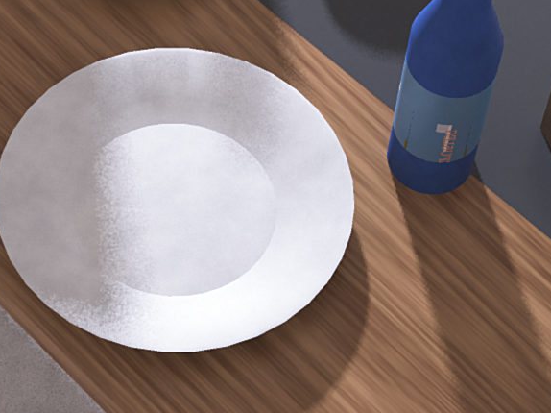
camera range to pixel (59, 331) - 1.38 m
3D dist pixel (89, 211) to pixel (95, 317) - 0.09 m
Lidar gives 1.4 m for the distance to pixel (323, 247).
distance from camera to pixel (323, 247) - 1.4 m
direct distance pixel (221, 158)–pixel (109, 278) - 0.12 m
